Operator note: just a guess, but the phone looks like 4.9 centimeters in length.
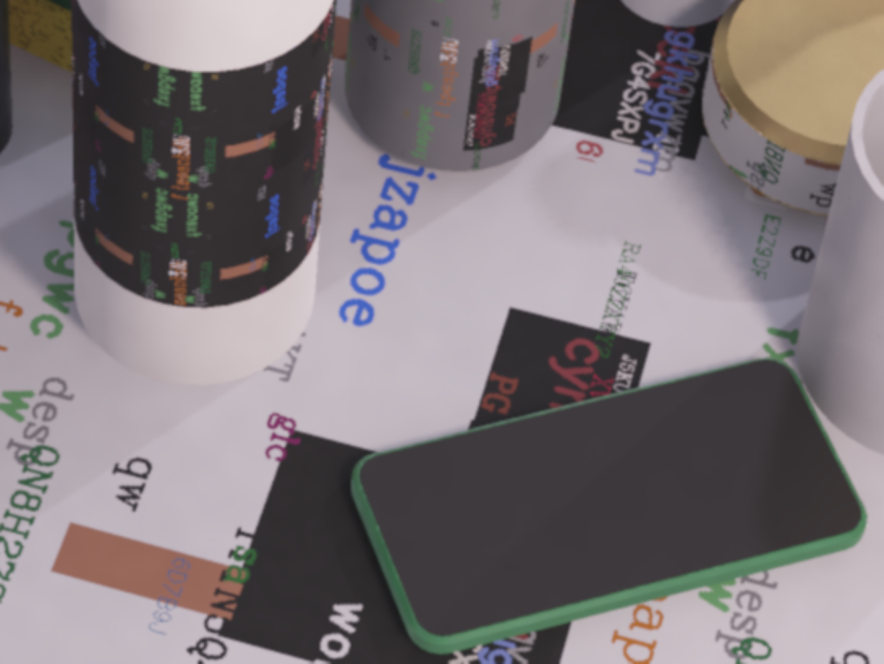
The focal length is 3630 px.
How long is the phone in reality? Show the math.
Depth ≈ 108.8 cm
Edge pixels: (379, 561), (831, 444)
Apparent size = √((831 − 379)² + (561 − 444)²) = 467 px
Actual size = depth × apparent size / focal length = 108.8 × 467 / 3630 = 14.0 cm
